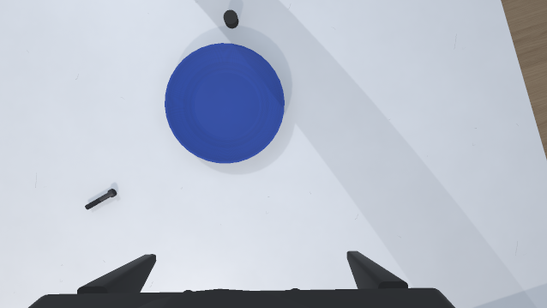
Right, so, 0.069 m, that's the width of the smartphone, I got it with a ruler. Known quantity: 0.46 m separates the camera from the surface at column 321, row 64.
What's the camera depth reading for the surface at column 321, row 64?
0.46 m
